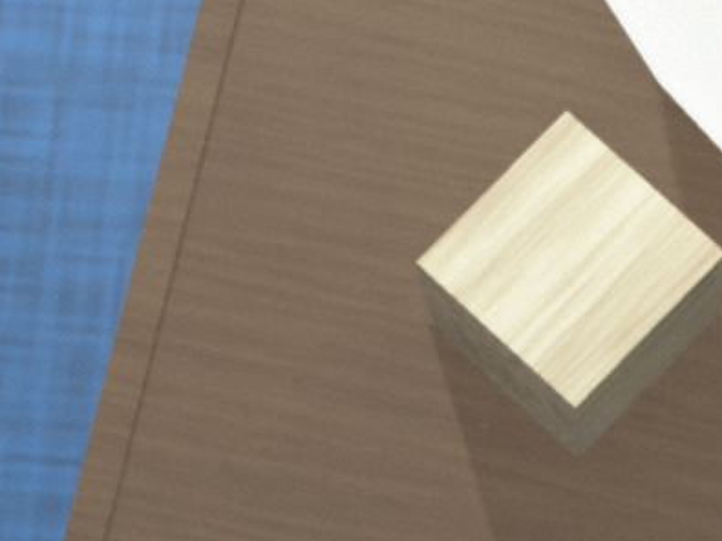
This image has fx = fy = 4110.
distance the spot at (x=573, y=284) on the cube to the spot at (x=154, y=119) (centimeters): 40
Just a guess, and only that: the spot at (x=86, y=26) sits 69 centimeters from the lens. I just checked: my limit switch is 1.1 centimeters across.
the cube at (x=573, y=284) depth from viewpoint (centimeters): 59
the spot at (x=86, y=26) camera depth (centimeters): 99
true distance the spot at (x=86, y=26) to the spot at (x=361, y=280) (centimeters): 38
